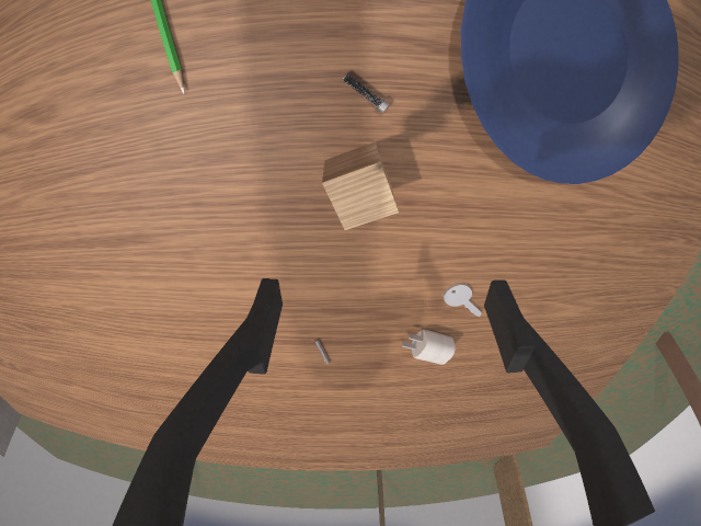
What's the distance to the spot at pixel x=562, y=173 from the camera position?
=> 21.1 centimetres
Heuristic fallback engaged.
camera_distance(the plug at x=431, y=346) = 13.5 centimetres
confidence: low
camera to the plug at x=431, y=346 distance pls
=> 31.9 centimetres
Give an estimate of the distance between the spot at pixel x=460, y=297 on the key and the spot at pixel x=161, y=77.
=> 29.8 centimetres
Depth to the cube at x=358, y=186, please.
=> 20.3 centimetres
